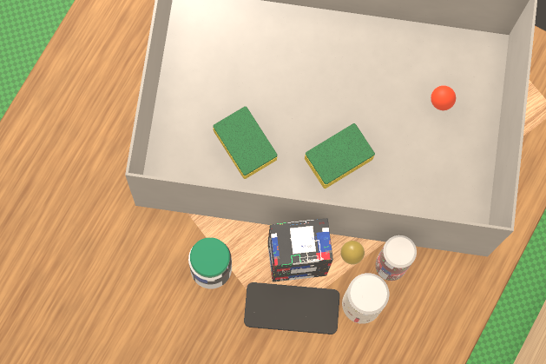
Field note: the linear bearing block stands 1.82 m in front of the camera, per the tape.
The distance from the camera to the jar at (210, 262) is 2.15 m.
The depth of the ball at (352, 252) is 2.24 m.
